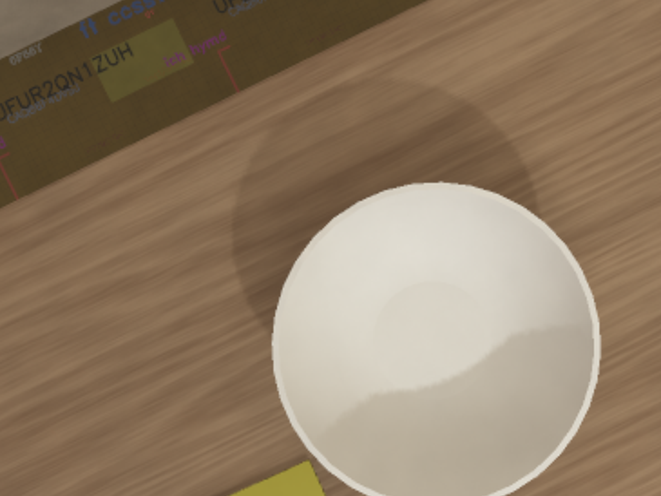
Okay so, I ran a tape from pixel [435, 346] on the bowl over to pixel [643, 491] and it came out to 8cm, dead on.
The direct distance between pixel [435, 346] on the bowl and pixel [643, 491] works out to 8cm.
